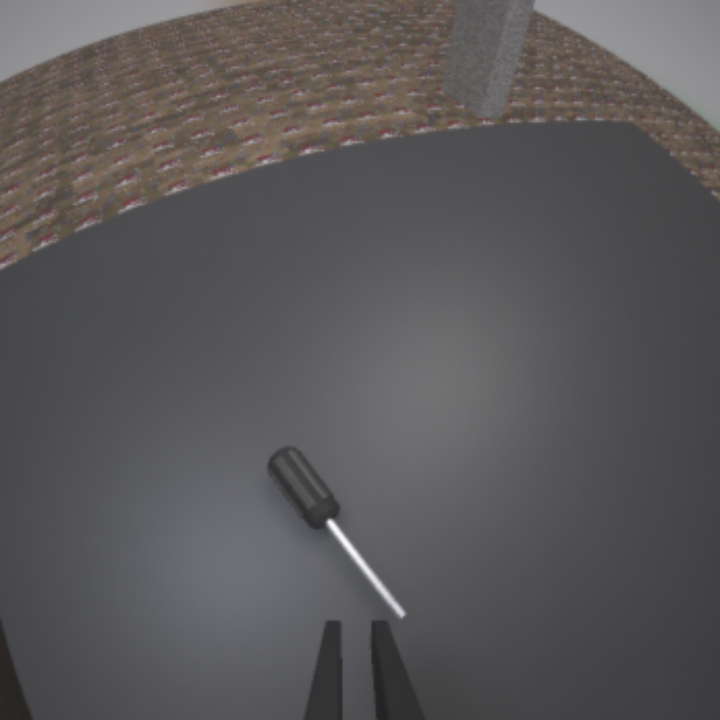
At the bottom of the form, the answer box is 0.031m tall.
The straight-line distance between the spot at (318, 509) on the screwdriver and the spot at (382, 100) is 2.466m.
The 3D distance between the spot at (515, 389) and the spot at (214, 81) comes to 2.753m.
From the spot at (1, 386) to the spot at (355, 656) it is 0.322m.
